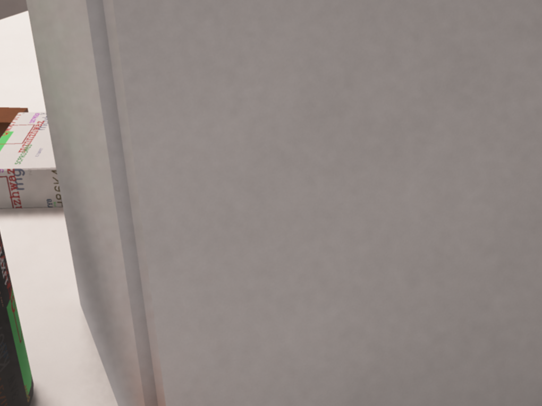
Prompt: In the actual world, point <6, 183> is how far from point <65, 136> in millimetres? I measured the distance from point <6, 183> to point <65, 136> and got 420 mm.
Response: 420

